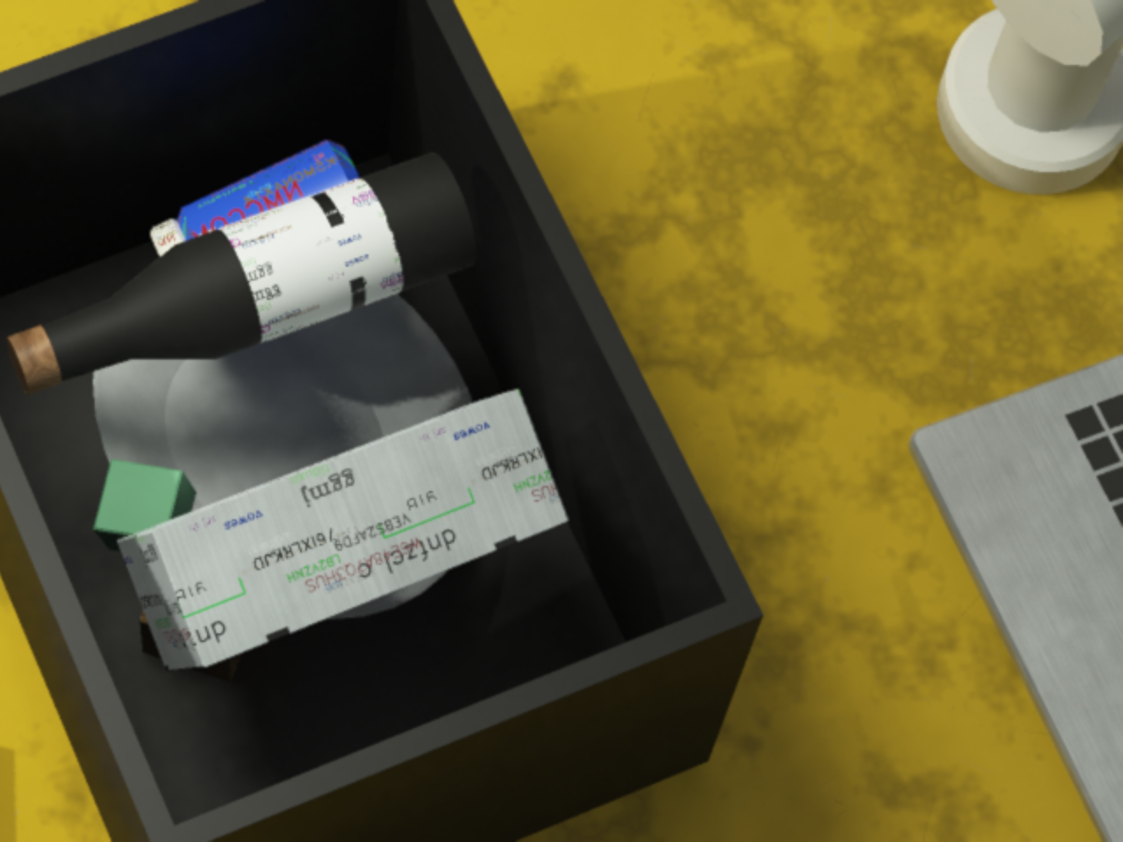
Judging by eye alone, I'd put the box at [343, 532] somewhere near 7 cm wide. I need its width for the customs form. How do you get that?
Depth ~ 166.8 cm
Edge pixels: (316, 463), (369, 598)
Apparent span = sqrt((369 - 316)**2 + (598 - 463)**2) = 145 px
Focal length ~ 3520 px
Real span = depth * apparent span / focal length = 166.8 * 145 / 3520 = 6.9 cm
